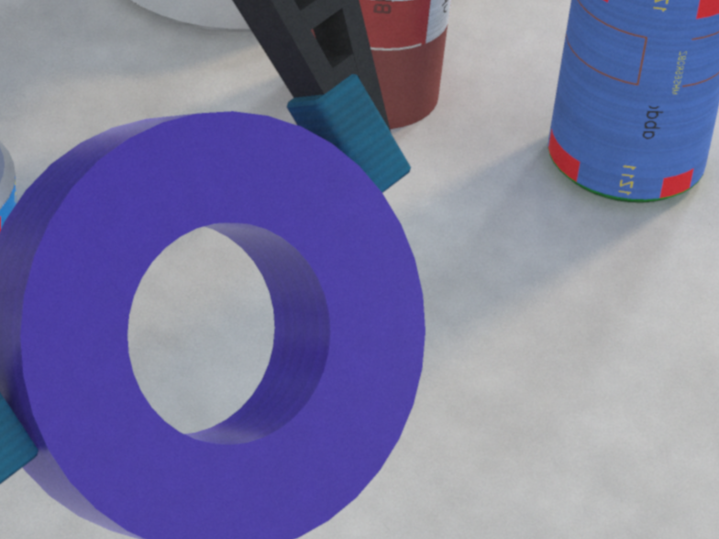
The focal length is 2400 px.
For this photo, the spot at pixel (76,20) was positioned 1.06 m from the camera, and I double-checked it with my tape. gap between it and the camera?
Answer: 1.06 m
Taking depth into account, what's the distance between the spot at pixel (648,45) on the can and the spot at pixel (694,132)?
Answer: about 0.051 m
